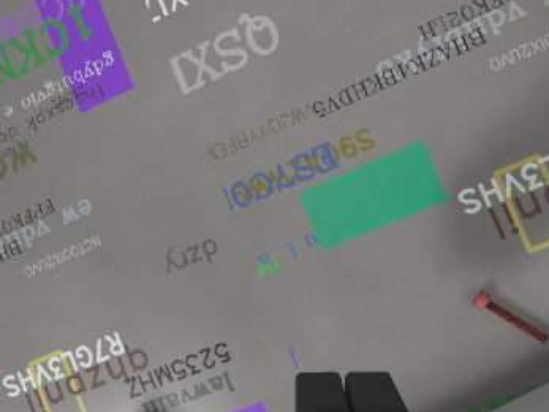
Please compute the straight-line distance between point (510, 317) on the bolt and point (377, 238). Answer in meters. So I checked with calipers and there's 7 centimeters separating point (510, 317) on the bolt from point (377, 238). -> 0.07 m.
